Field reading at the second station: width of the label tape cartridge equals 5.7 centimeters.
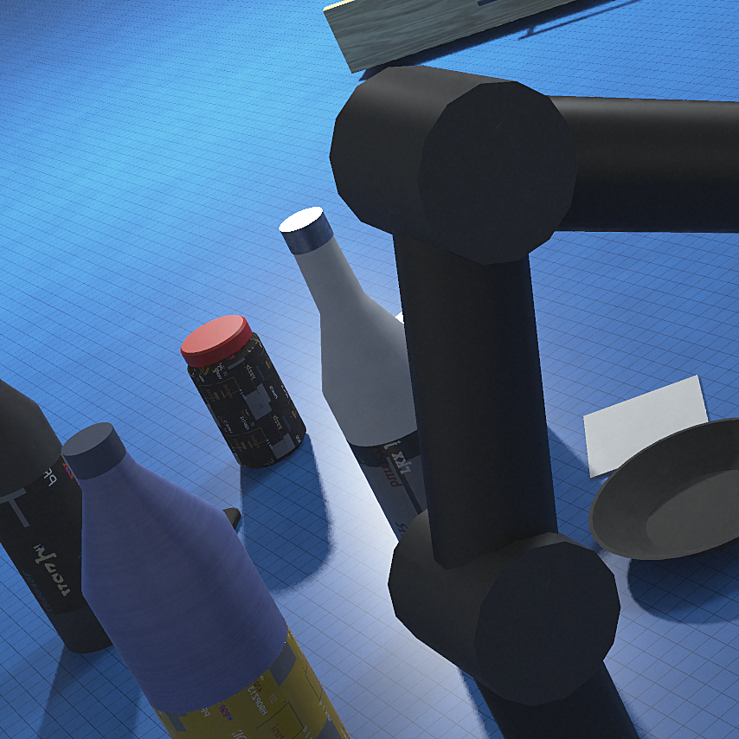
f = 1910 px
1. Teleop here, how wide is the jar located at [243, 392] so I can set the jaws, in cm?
6.5 centimeters.
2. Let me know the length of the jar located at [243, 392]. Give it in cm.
13.1 centimeters.
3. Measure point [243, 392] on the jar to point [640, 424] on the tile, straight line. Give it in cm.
35.6 centimeters.
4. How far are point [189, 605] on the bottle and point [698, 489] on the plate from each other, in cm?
43.4 centimeters.
